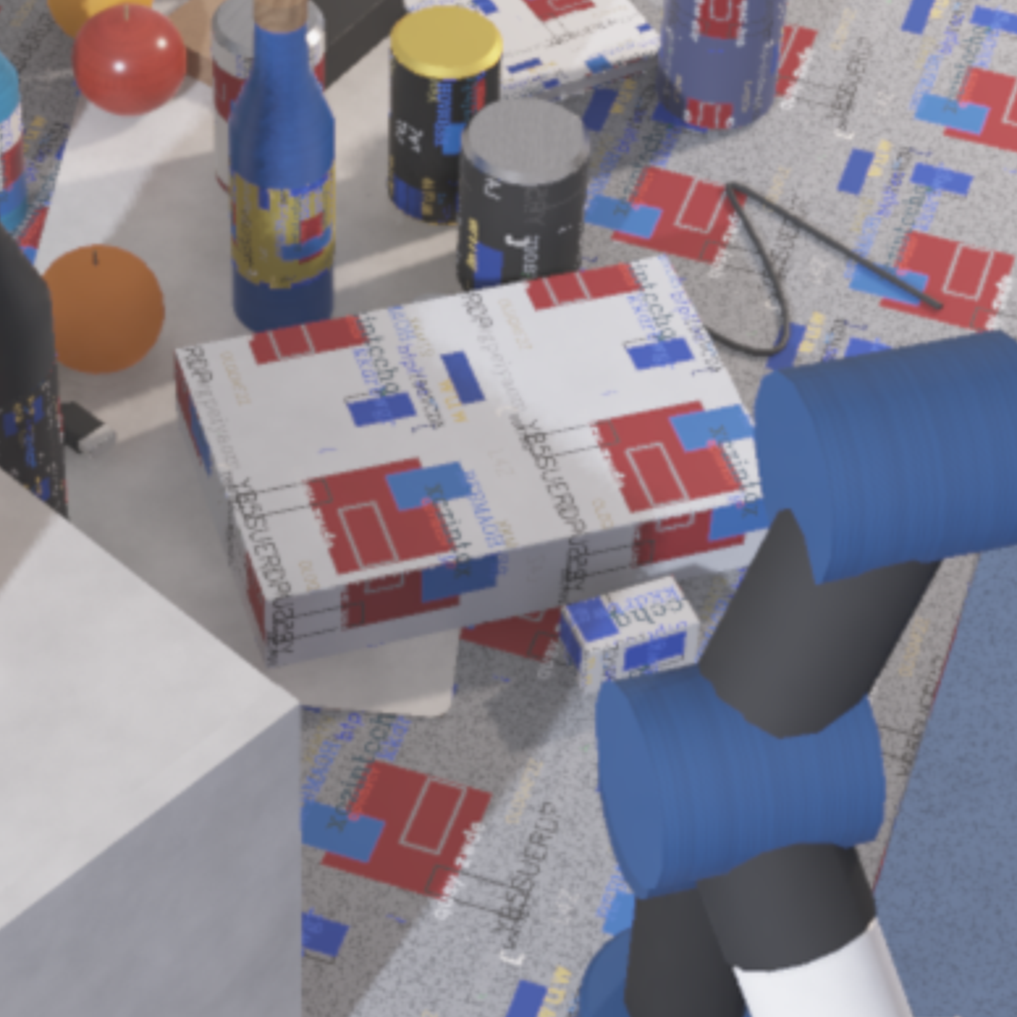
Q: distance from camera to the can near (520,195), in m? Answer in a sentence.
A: The range from the camera to the can near (520,195) is 1.89 meters.
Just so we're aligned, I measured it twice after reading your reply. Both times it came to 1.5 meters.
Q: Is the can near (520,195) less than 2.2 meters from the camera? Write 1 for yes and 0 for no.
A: 1
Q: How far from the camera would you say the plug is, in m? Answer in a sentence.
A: The range from the camera to the plug is 1.48 meters.
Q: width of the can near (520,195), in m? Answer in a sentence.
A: The span of the can near (520,195) from edge to edge is 0.06 meters.
